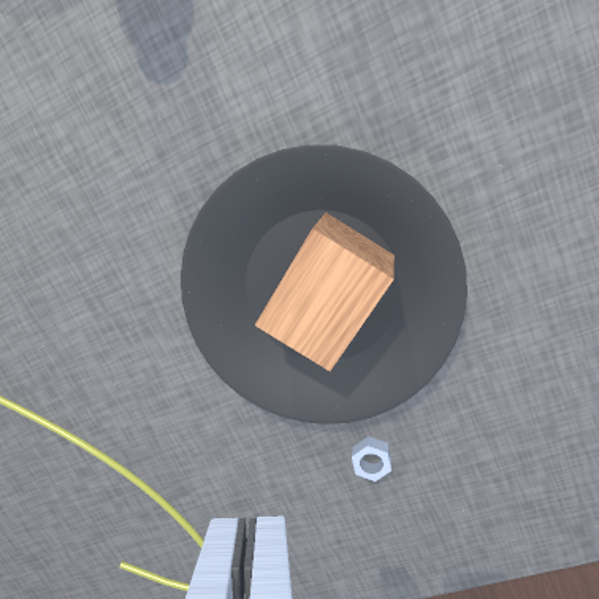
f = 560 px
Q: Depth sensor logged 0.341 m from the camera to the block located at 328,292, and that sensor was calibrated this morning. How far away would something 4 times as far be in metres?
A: 1.364 m
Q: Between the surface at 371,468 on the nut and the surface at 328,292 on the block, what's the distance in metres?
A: 0.178 m
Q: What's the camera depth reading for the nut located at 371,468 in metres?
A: 0.444 m
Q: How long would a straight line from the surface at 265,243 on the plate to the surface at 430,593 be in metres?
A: 0.336 m
